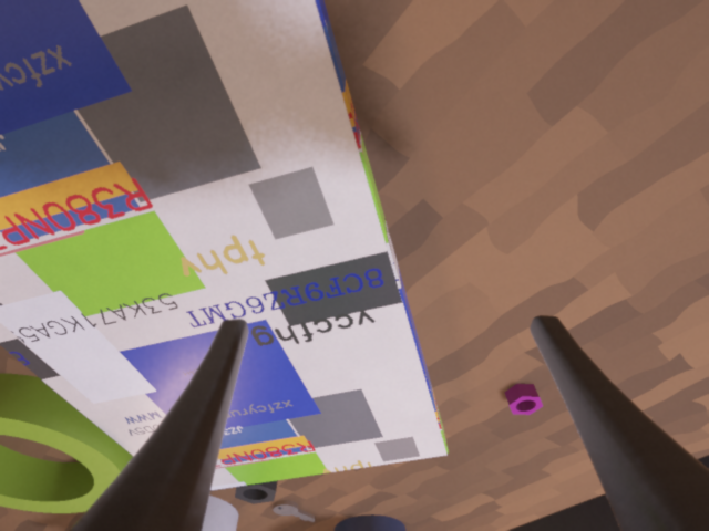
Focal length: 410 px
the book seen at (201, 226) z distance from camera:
13.8 cm.
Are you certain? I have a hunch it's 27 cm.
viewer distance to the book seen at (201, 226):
13.8 cm.
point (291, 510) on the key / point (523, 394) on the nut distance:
20 cm.
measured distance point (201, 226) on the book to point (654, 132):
15.6 cm.
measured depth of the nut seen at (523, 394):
21.4 cm.
